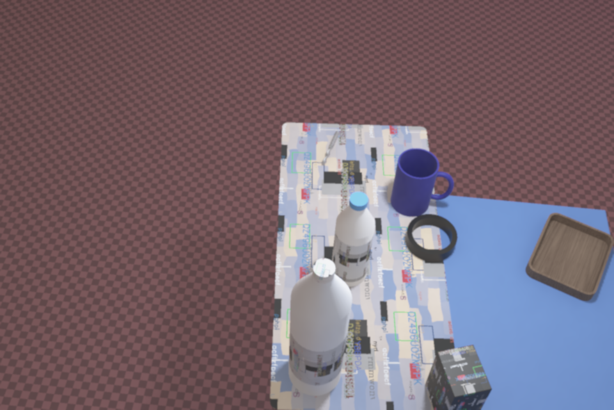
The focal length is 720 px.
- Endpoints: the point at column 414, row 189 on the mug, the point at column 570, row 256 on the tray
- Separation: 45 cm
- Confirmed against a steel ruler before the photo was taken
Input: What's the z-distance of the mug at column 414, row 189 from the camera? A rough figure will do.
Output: The camera is 189 cm from the mug at column 414, row 189.
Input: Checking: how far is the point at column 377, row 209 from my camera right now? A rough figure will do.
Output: That's 199 cm.
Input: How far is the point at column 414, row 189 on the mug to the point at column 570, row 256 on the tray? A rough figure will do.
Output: No need to estimate: it's 45 cm.
